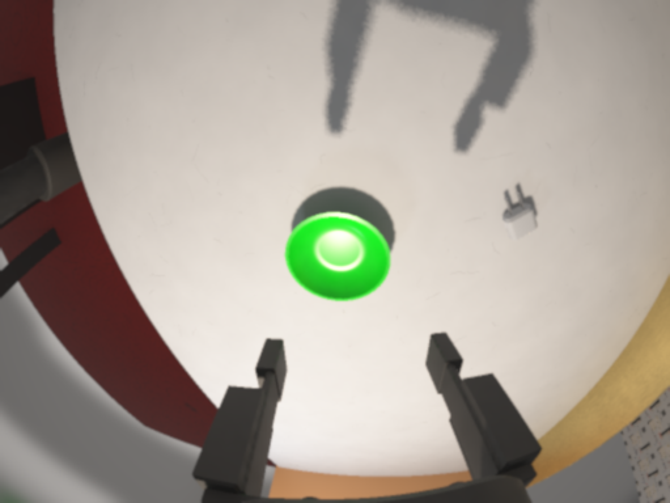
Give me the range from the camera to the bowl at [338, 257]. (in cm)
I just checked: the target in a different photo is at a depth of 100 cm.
about 26.1cm

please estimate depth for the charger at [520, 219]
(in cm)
about 20.3cm

